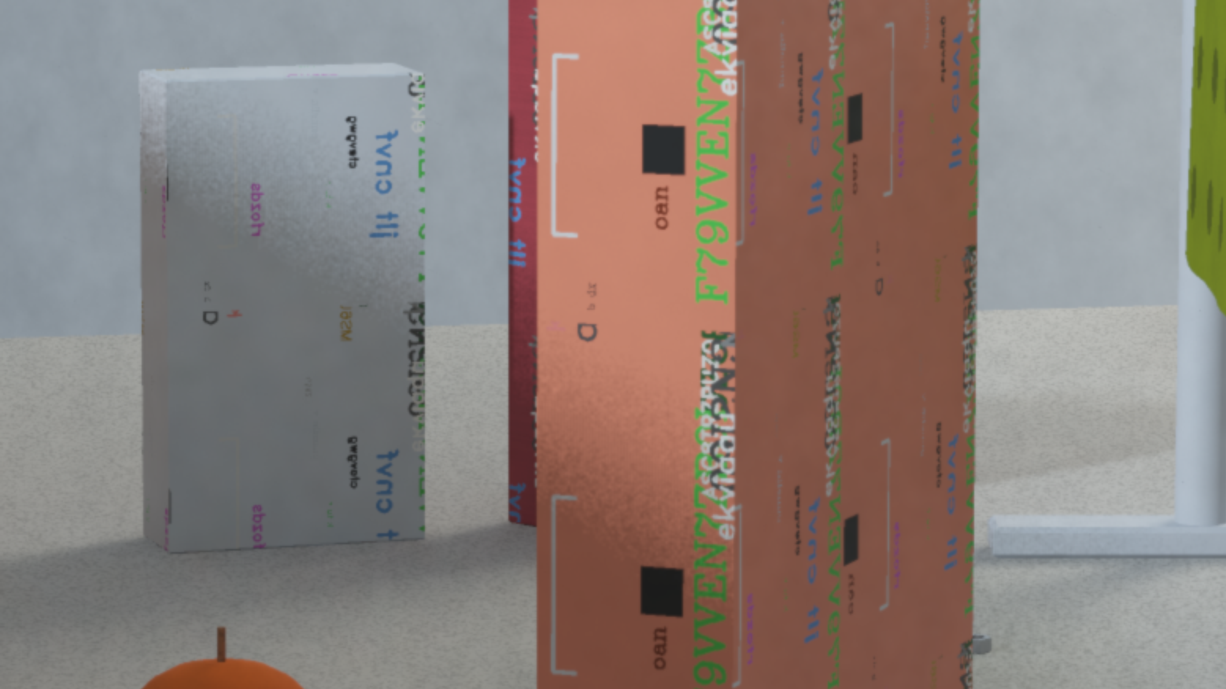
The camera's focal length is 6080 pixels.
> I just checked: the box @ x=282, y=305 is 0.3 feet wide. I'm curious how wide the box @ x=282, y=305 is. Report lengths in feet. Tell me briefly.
0.3 feet
